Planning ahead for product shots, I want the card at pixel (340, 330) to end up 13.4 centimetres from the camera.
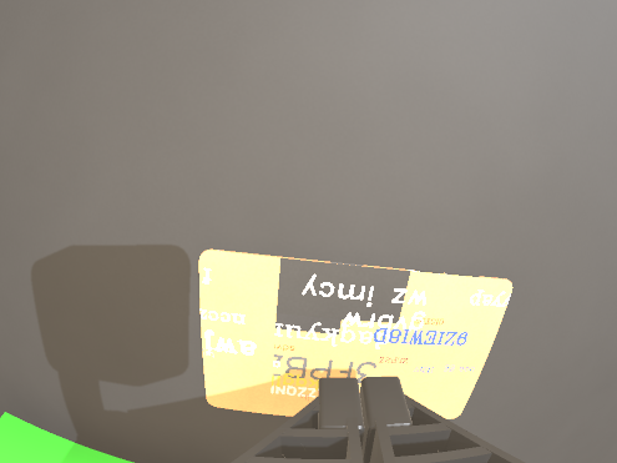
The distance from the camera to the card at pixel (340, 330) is 8.9 centimetres.
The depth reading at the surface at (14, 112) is 7.2 centimetres.
